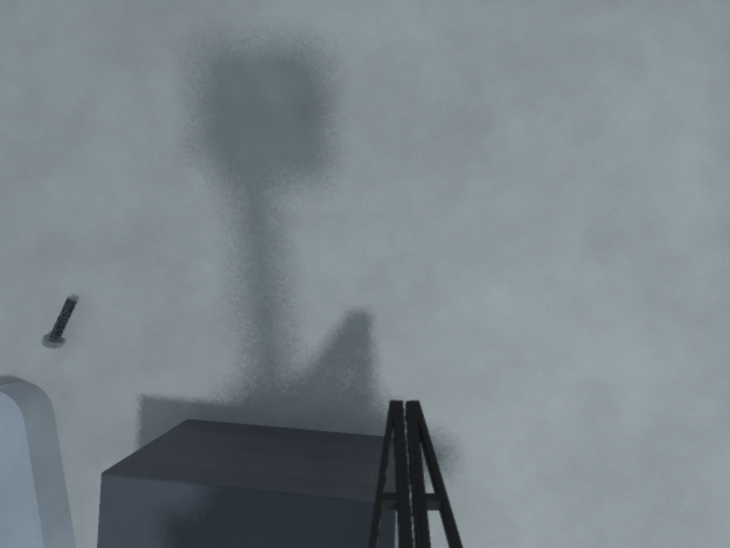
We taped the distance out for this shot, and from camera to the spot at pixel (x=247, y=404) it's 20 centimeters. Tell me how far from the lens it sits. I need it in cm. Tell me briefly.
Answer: It's 20 centimeters.
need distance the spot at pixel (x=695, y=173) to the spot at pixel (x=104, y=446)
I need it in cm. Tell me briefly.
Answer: It comes to 31.8 centimeters.
